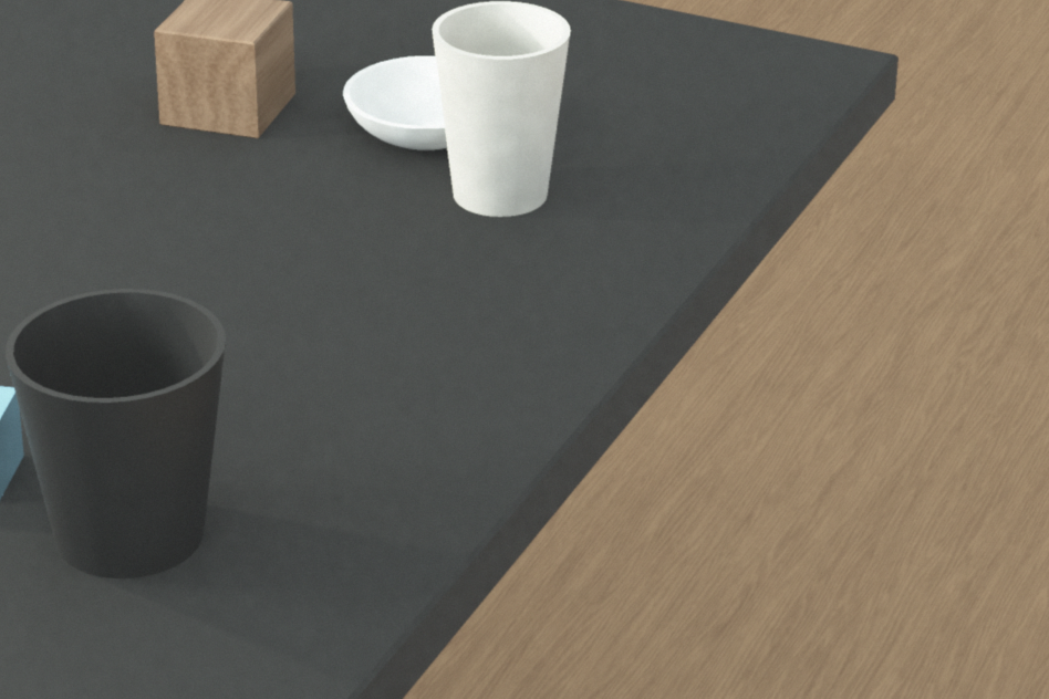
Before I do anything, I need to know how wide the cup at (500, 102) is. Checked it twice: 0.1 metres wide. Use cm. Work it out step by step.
True size ≈ 10.0 cm (as stated)
There's nothing to calculate: the width is 10.0 cm.
